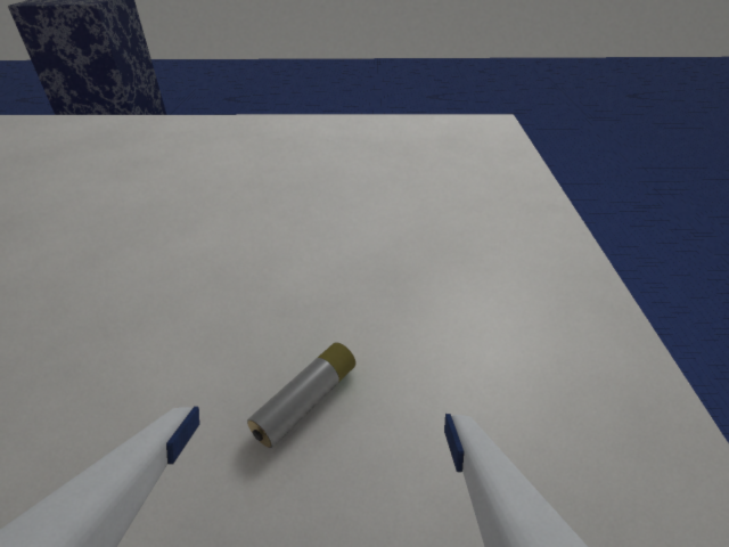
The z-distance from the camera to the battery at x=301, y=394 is 18 cm.
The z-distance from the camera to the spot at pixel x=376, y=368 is 20.7 cm.
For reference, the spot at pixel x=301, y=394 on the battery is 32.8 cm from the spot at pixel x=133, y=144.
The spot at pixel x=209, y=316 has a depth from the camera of 23 cm.
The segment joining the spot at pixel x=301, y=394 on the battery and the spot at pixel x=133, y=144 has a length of 32.8 cm.
